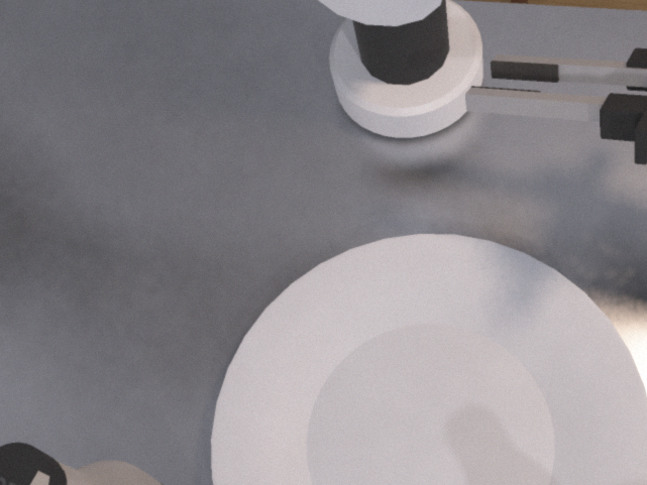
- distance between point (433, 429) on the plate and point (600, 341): 110 millimetres
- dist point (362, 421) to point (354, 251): 106 millimetres
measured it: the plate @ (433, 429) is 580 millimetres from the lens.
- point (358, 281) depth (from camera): 616 millimetres
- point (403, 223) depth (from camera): 646 millimetres
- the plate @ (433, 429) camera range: 580 millimetres
